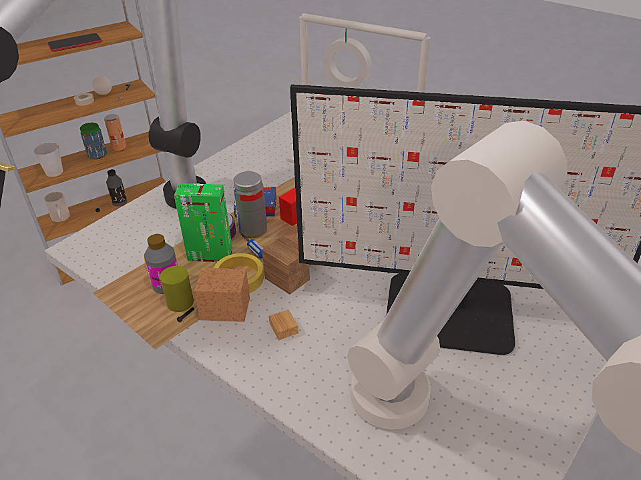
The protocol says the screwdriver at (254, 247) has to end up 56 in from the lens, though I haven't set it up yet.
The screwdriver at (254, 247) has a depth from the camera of 47.3 in.
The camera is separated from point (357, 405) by 35.5 in.
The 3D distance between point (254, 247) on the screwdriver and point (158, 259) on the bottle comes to 8 in.
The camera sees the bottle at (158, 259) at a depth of 42.4 in.
